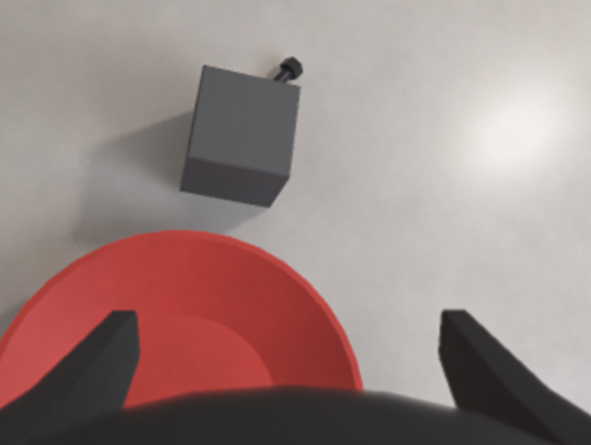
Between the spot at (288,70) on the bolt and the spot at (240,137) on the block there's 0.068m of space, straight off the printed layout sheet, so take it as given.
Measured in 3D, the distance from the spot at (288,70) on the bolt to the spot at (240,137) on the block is 0.068m.
